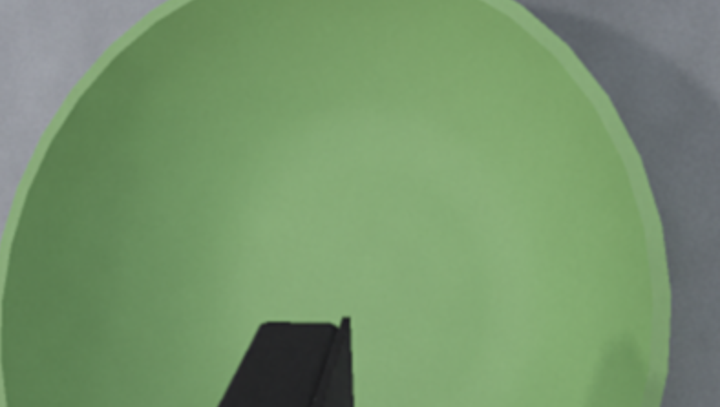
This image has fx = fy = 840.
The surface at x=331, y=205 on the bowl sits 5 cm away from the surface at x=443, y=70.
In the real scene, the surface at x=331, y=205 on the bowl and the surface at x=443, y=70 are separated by 5 cm, point to point.
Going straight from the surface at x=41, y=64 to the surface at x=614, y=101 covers 18.4 cm.
